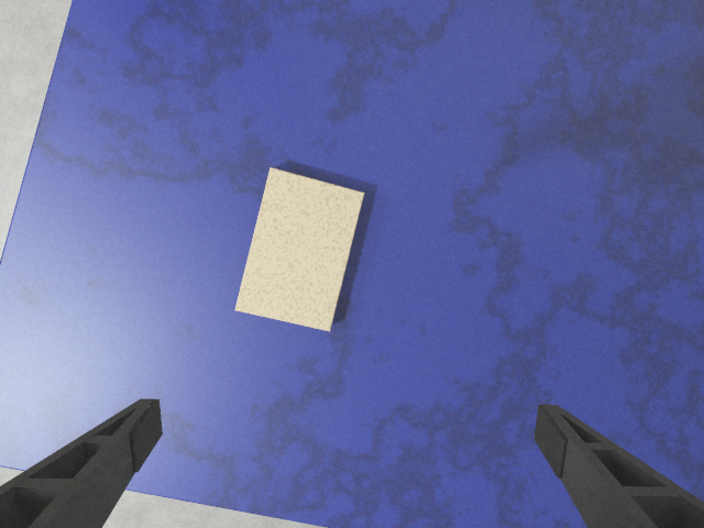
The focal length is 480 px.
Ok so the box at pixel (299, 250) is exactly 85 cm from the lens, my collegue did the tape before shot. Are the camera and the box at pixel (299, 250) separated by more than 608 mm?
Yes.
